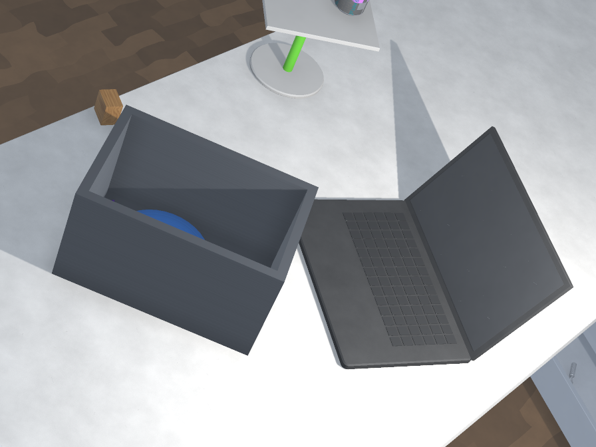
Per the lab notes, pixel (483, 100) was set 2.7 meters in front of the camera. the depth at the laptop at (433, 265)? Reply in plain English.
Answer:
In camera coordinates, the laptop at (433, 265) has a depth of 2.3 meters.
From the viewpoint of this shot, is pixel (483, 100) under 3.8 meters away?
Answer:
yes
